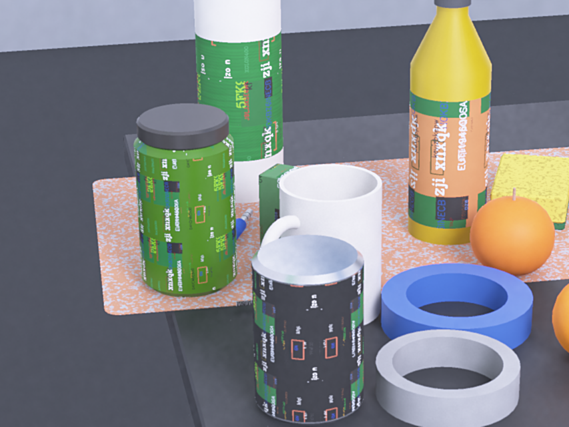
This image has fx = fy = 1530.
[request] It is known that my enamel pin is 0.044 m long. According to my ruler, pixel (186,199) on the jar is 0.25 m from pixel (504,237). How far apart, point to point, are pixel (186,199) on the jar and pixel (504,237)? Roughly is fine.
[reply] 0.25 m
